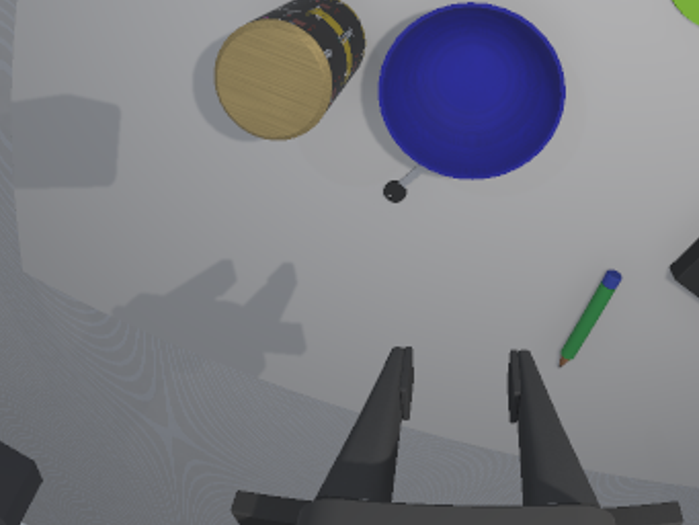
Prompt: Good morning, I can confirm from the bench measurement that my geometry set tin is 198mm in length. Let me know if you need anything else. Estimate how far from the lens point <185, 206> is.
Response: 501mm.

